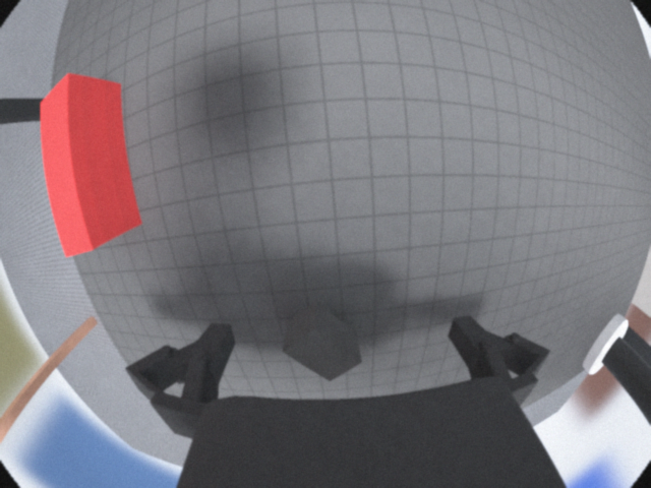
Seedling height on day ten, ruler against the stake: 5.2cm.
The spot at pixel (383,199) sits 8.9cm from the camera.
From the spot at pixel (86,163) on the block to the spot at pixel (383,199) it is 11.7cm.
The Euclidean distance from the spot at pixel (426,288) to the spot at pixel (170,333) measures 13.9cm.
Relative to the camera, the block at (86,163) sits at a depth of 5.5cm.
